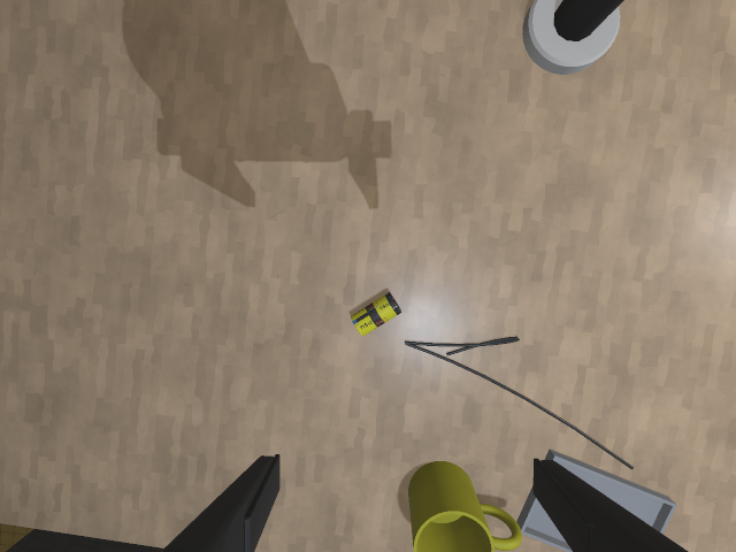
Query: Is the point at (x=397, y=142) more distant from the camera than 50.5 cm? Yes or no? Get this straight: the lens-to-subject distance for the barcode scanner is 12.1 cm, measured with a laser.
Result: no
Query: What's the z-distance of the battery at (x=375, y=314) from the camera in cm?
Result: approx. 40.4 cm
